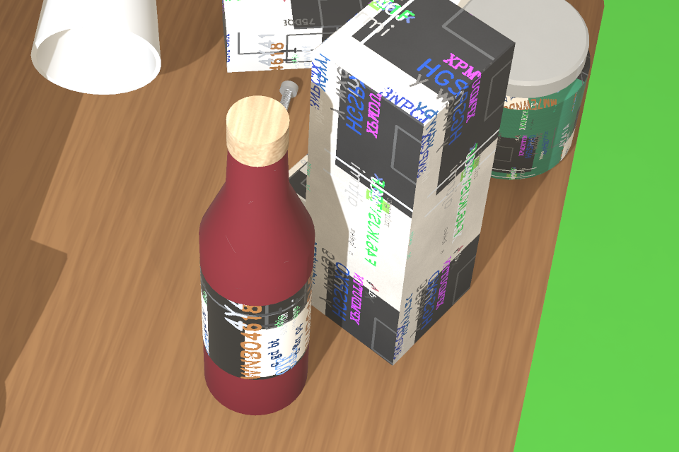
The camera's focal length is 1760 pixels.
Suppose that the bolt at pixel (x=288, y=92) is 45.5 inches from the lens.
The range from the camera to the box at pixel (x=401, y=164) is 35.4 inches.
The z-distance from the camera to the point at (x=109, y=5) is 40.7 inches.
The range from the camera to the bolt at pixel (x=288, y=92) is 45.5 inches.
